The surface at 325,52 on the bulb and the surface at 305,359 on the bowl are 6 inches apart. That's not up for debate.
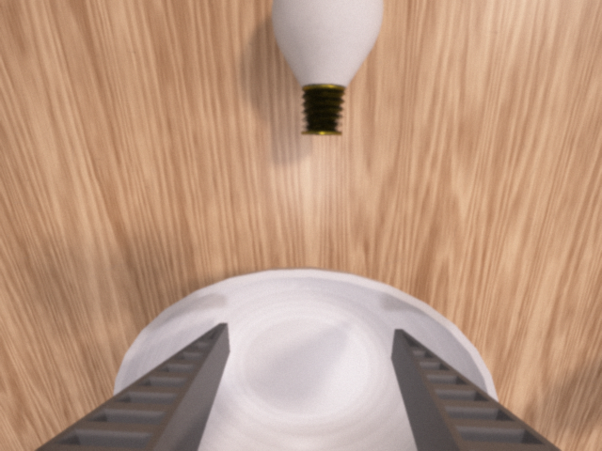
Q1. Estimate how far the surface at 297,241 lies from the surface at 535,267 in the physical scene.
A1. 4.9 inches.

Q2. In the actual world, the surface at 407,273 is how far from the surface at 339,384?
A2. 3.2 inches.

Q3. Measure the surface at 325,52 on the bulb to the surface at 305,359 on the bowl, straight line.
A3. 6 inches.

